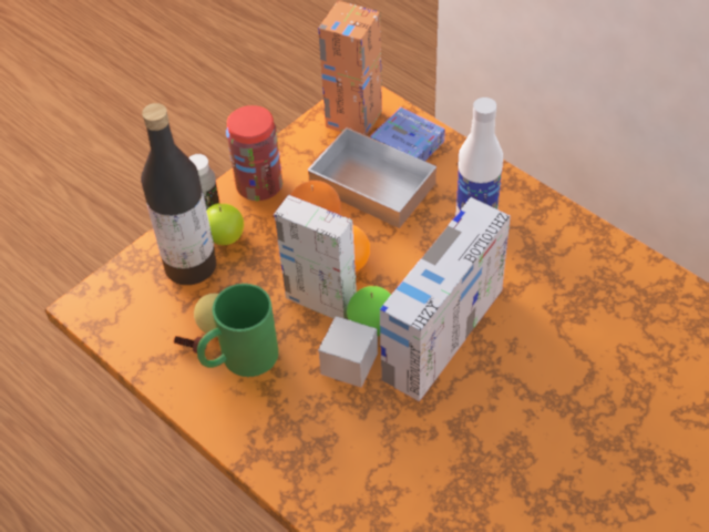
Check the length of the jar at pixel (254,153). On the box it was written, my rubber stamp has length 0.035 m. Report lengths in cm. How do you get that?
Depth ≈ 165.7 cm
Opposite edges: (247, 107), (263, 200)
Span in the image = √((263 − 247)² + (200 − 107)²) = 94 px
Focal length ≈ 1130 px
Actual span = depth × span in the image / focal length = 165.7 × 94 / 1130 = 13.8 cm
